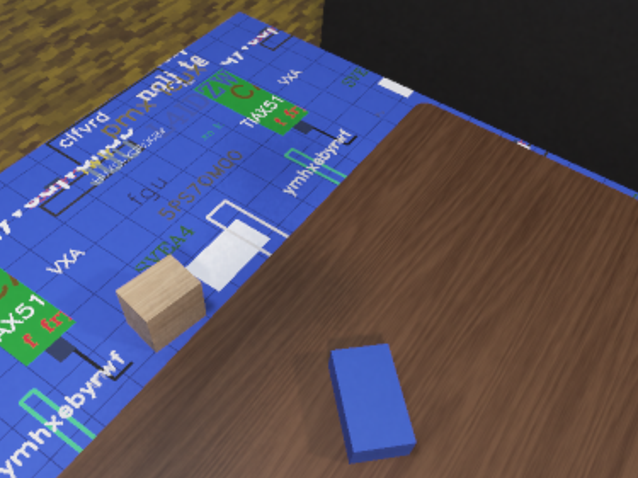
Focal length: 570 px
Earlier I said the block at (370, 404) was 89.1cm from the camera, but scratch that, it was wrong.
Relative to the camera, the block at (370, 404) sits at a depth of 34.2cm.
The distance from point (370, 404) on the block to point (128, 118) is 34.2cm.
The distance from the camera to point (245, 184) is 48.3cm.
